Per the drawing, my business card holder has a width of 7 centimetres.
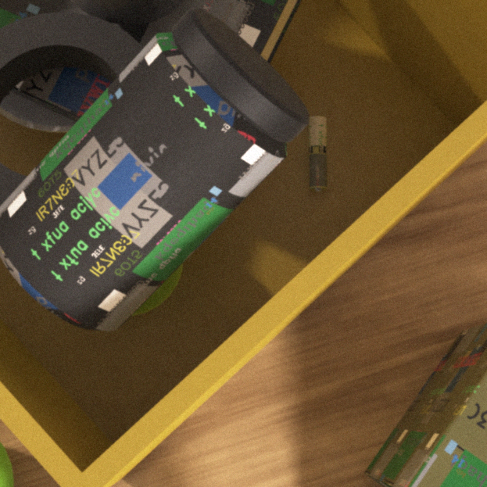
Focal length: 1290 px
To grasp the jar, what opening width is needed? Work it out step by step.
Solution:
Distance from the camera ≈ 57.7 cm
Opposite edges: (83, 114), (208, 236)
Size in pixels = √((208 - 83)² + (236 - 114)²) = 175 px
Real size = distance from the camera × size in pixels / focal length = 57.7 × 175 / 1290 = 7.8 cm
